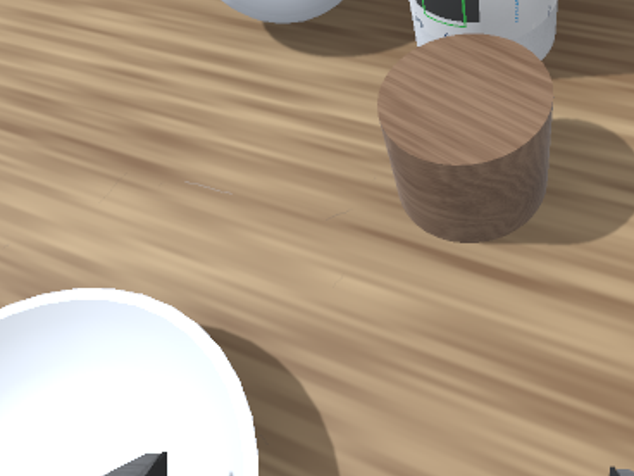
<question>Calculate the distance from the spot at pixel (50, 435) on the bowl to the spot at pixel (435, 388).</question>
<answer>approx 0.091 m</answer>
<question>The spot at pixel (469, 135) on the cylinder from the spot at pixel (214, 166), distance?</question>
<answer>It's about 0.087 m.</answer>
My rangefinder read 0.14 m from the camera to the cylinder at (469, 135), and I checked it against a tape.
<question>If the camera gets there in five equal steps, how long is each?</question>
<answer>Going by the figure you gave, it's 0.028 m.</answer>
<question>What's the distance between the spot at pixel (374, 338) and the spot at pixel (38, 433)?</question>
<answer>Straight line: 0.081 m.</answer>
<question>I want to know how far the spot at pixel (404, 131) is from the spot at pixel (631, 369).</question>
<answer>I get 0.072 m.</answer>
